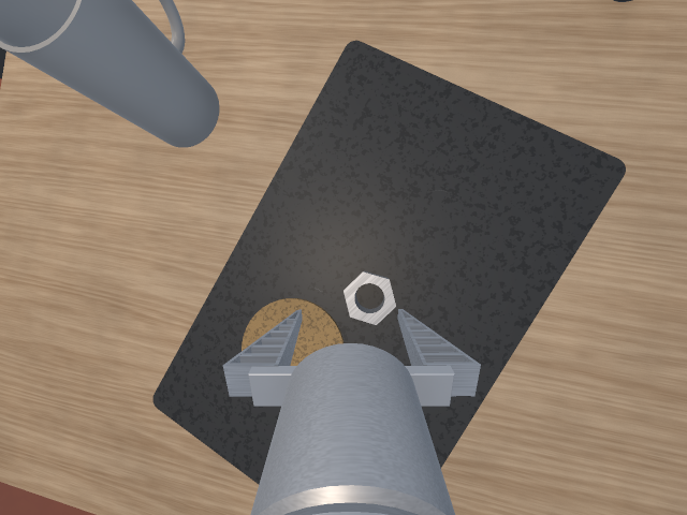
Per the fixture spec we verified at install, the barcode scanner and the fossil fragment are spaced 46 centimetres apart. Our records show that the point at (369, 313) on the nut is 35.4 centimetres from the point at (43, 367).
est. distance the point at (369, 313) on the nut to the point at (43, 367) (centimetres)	35.4
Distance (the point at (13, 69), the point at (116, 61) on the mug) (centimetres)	27.1
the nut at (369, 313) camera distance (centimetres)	20.2
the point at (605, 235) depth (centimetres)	20
